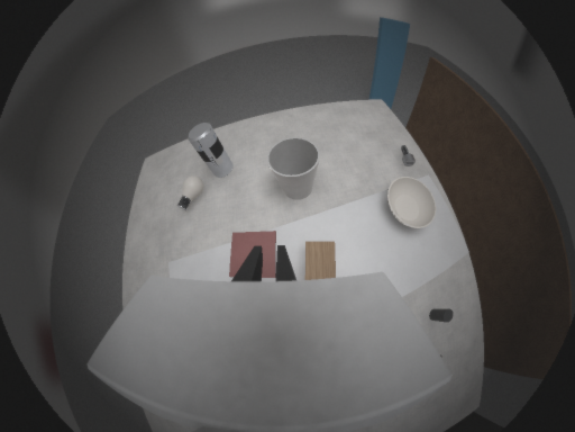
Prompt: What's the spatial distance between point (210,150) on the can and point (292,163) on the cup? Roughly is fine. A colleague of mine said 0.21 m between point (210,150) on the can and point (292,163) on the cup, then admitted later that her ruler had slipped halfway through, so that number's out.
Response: 0.17 m

